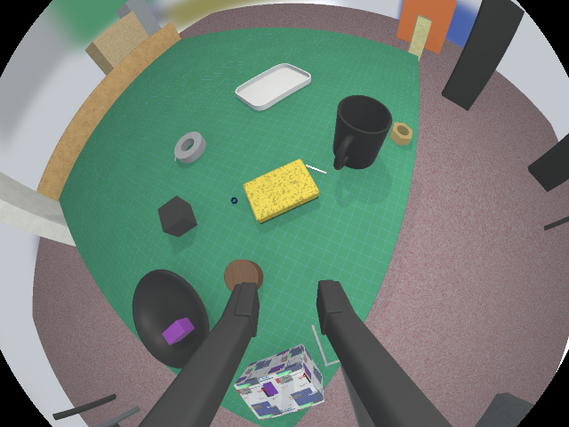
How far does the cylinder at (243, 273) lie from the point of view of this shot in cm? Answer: Roughly 24 centimeters from the viewpoint.
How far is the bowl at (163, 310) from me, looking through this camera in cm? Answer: About 27 centimeters.
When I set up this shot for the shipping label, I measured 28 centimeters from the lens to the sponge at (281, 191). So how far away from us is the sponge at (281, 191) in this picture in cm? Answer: It's 28 centimeters.
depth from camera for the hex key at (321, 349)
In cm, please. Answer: Depth: 23 centimeters.
